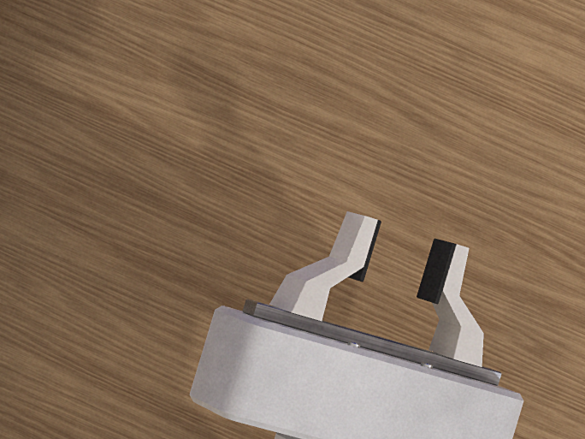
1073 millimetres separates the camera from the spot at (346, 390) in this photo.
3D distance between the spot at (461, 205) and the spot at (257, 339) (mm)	196
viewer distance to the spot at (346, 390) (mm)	1073
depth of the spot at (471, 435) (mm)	1099
